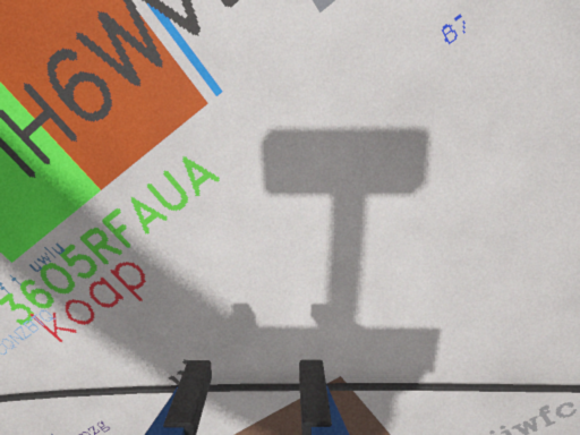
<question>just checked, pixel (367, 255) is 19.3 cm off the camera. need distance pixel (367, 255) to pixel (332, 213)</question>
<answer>3.1 cm</answer>
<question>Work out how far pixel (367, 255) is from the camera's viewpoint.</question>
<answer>19.3 cm</answer>
